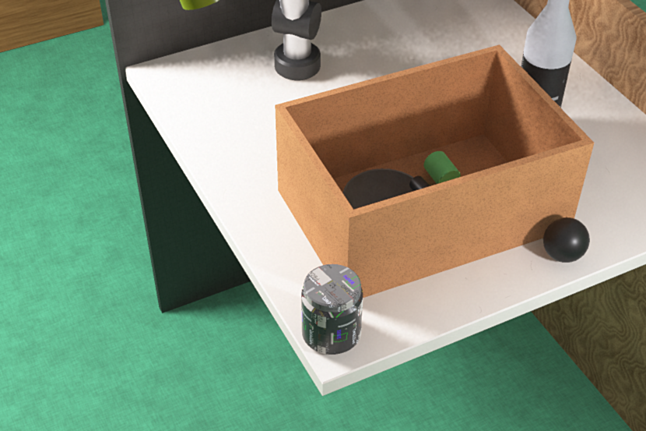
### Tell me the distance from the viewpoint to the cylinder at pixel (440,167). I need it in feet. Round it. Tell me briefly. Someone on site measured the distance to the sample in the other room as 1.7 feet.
About 5 feet from the camera.

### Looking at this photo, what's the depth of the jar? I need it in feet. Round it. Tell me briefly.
4 feet or so.

